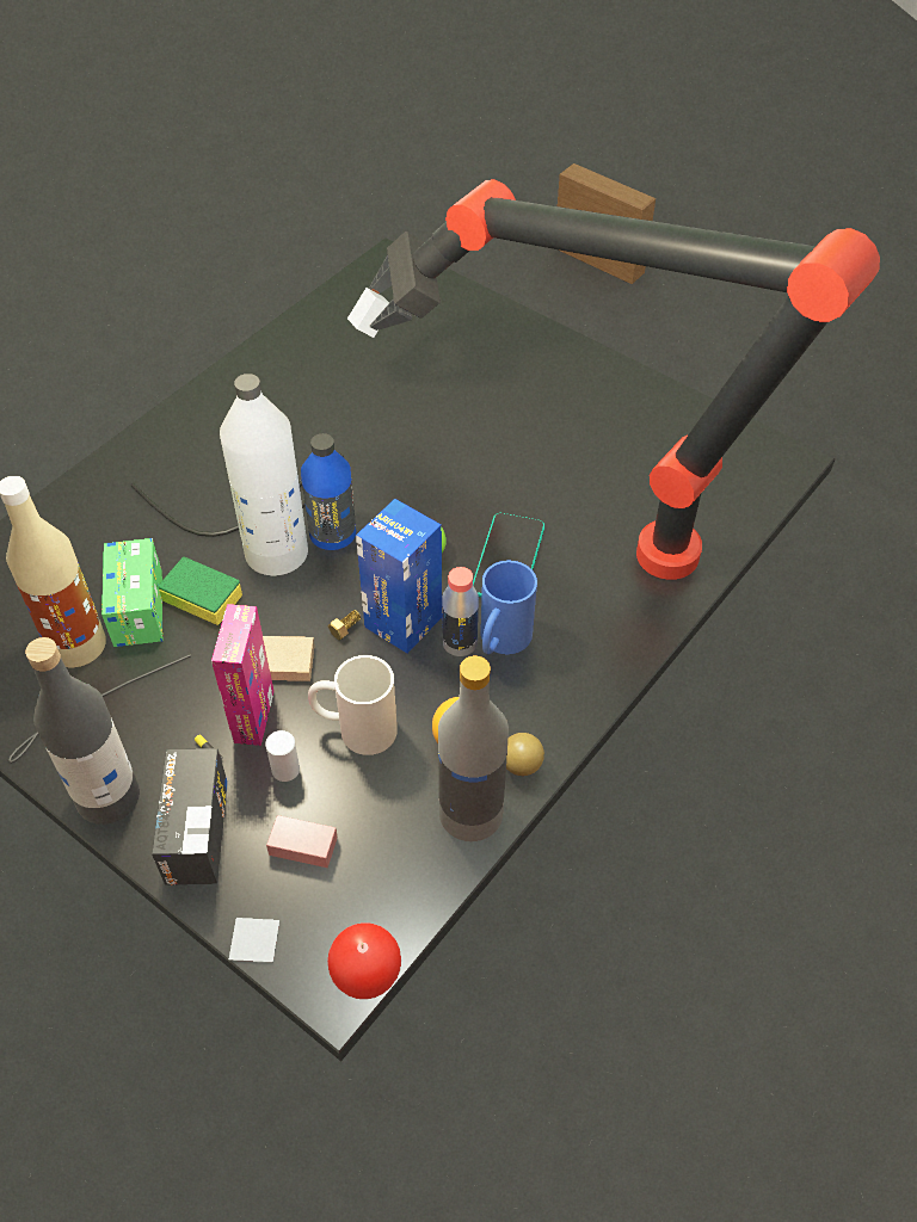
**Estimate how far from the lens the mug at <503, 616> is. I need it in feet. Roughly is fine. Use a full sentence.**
The distance from the camera to the mug at <503, 616> is 5 feet.

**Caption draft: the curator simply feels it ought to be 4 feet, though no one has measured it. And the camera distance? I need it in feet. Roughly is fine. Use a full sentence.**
The mug at <503, 616> has a depth from the camera of 5 feet.

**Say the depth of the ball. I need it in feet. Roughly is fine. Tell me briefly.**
The depth at the ball is 5 feet.

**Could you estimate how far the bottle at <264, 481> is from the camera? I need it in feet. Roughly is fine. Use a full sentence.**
The bottle at <264, 481> has a depth from the camera of 5 feet.

